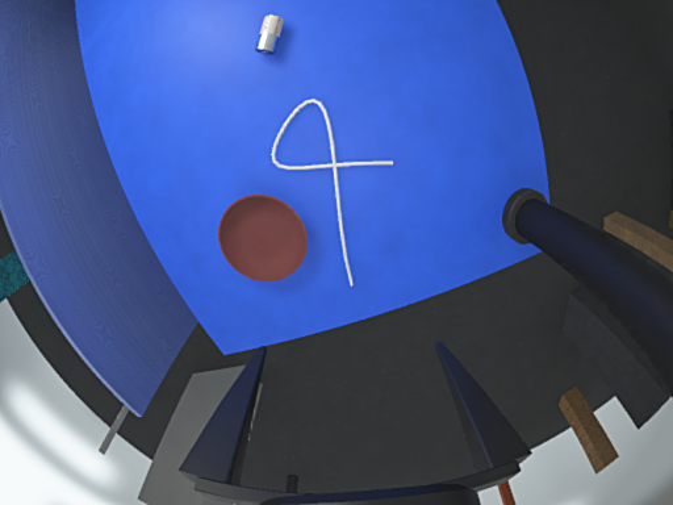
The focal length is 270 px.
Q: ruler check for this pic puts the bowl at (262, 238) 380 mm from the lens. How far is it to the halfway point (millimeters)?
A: 190 mm
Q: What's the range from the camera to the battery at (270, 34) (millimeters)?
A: 246 mm
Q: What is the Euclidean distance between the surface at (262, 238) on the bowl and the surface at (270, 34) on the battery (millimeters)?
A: 281 mm
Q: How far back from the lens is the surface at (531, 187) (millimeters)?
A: 343 mm
